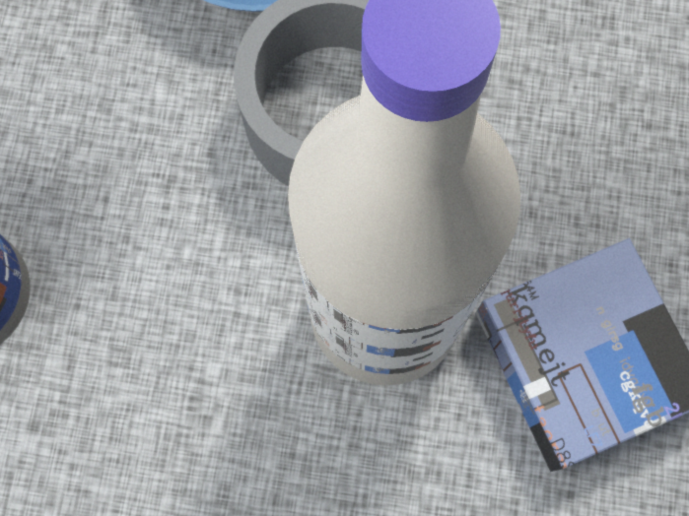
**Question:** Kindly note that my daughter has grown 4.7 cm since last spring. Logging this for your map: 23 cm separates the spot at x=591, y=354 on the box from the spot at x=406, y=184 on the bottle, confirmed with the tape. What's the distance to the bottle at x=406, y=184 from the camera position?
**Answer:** Approximately 26.9 cm.

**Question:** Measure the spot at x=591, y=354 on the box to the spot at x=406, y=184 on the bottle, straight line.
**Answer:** 23 cm.

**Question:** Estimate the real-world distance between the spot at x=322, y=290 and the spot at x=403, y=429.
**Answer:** Approximately 16.7 cm.

